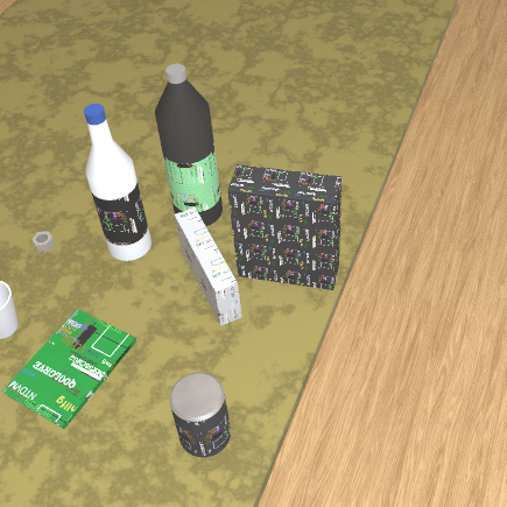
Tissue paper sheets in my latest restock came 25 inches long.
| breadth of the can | 2.8 inches |
